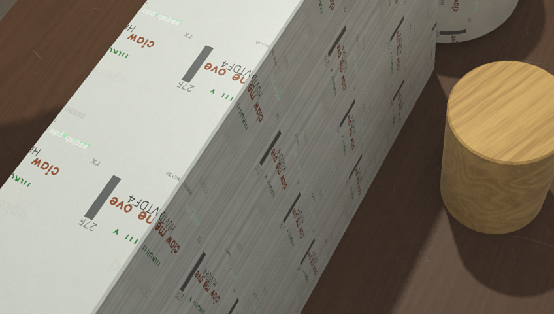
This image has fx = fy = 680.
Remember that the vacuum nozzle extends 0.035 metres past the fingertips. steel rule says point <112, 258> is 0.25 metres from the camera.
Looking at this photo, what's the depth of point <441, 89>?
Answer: 0.555 metres.
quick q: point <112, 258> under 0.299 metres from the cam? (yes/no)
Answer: Yes.
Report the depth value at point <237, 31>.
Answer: 0.292 metres.
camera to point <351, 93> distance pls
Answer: 0.401 metres.
